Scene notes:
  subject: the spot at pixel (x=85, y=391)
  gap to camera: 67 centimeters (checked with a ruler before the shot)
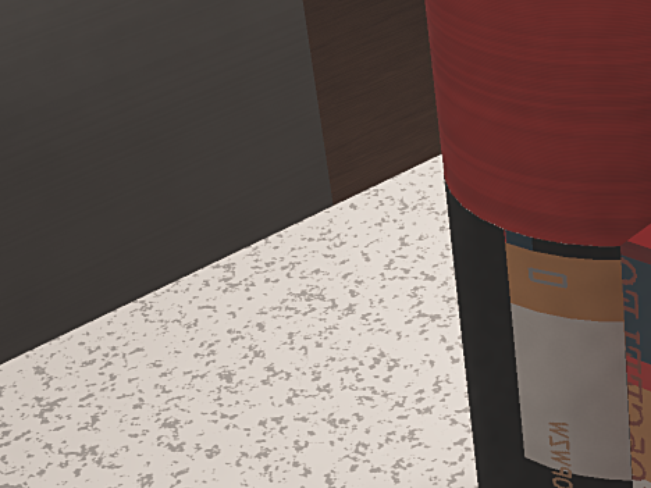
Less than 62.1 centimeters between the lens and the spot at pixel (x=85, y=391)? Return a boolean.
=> False
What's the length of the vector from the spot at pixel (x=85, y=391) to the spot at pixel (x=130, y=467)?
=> 6.2 centimeters
